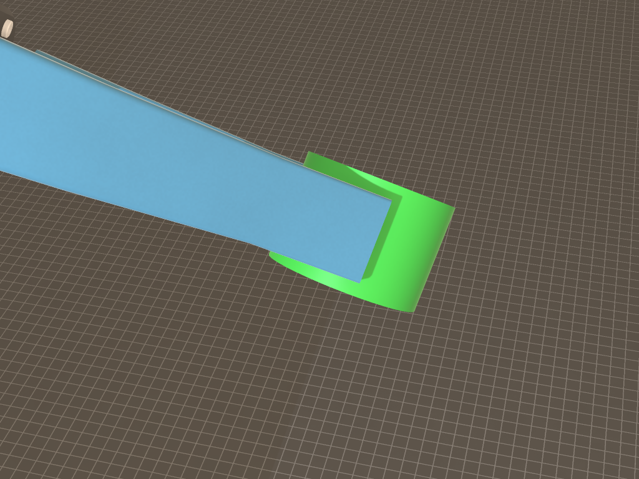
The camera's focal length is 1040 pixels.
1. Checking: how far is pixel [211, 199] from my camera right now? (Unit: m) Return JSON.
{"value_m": 0.245}
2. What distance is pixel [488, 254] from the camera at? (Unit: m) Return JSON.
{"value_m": 1.684}
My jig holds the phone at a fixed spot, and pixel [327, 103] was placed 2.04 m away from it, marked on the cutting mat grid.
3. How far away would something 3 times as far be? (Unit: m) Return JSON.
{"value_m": 6.12}
